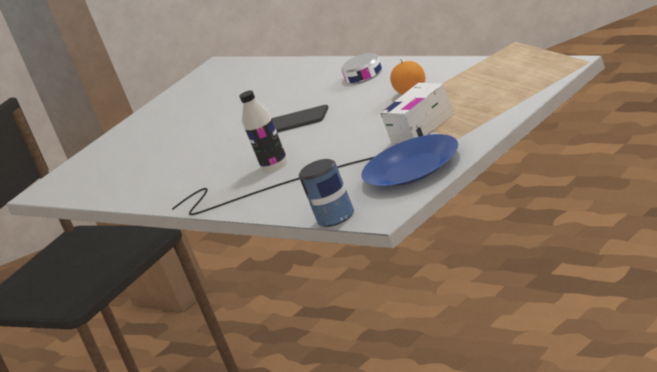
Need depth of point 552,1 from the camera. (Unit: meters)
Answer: 6.78 metres
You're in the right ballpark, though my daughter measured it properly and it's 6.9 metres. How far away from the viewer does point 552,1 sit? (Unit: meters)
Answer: 6.9 metres
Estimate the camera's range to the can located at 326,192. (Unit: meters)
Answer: 4.04 metres
